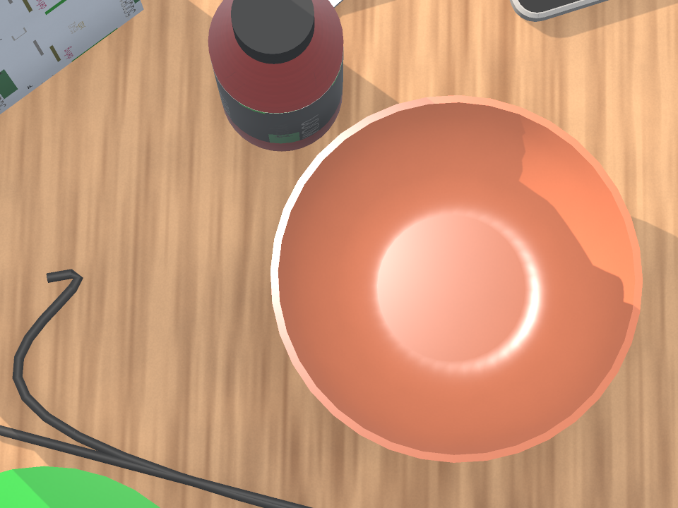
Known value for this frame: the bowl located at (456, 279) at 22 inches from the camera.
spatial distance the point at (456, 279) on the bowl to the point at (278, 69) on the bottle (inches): 4
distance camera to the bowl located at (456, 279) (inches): 22
